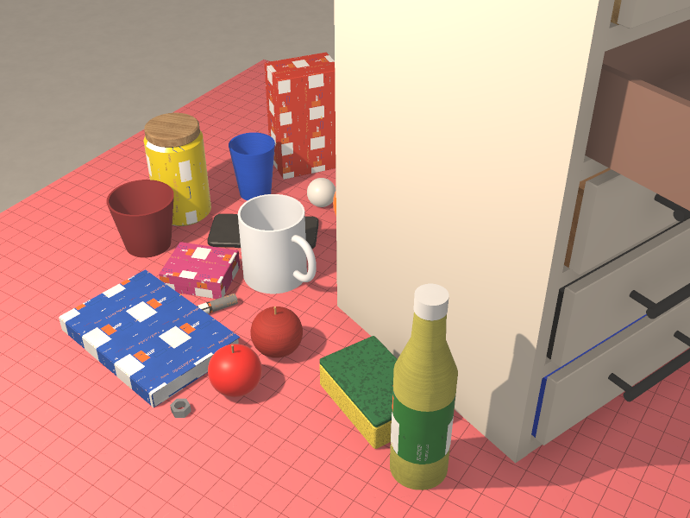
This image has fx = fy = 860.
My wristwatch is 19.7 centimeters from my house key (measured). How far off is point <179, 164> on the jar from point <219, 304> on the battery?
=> Roughly 21.5 centimeters in a straight line.
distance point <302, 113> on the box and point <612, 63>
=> Roughly 61.8 centimeters.
